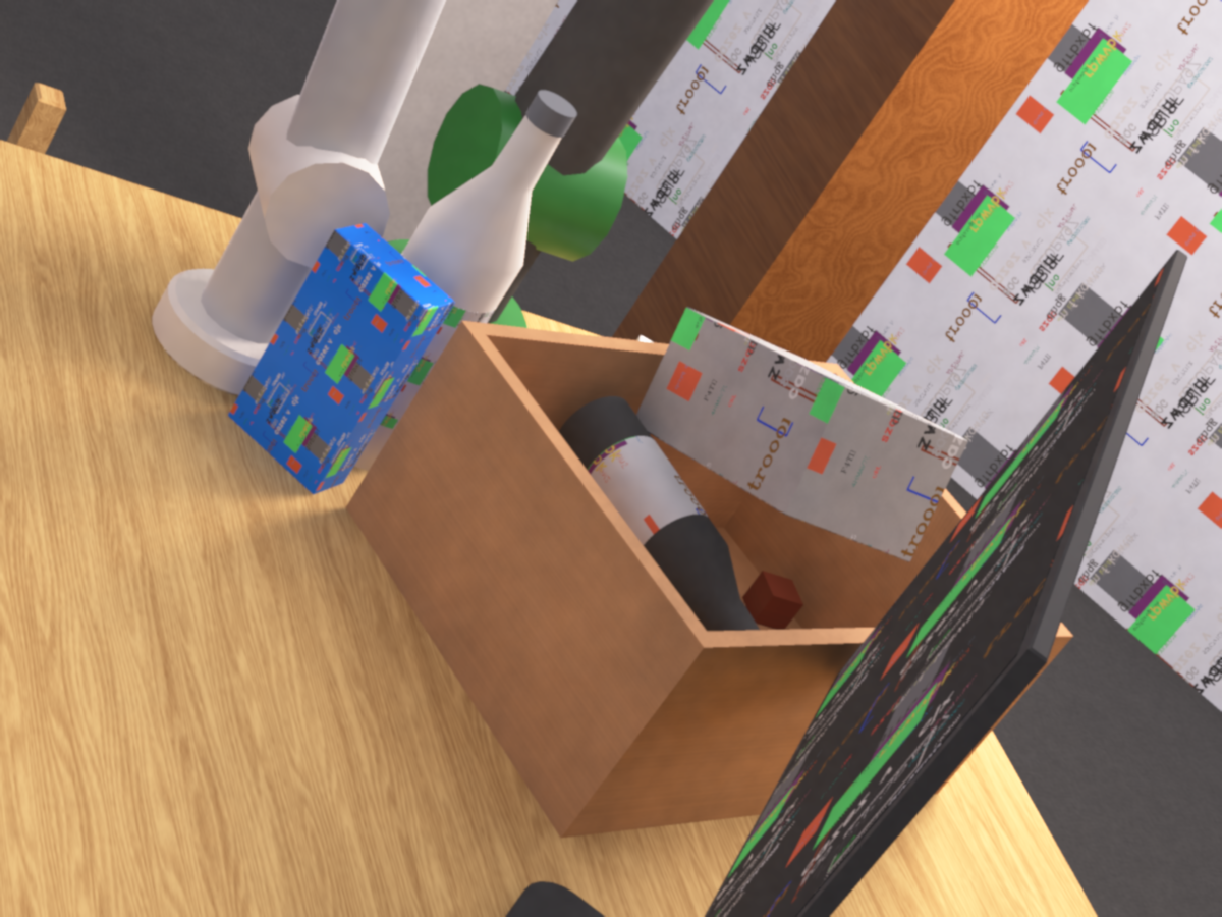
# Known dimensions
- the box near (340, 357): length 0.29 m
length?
0.29 m
